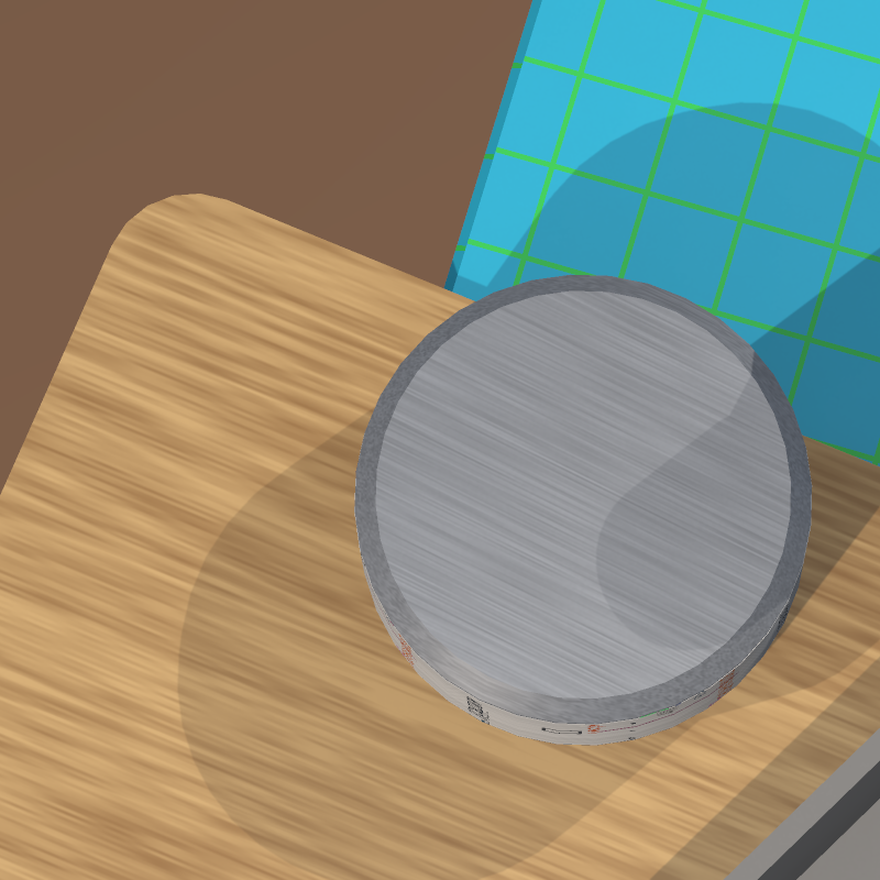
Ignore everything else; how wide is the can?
approximately 0.085 m

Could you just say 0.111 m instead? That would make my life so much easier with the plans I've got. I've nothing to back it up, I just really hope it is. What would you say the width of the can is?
approximately 0.085 m

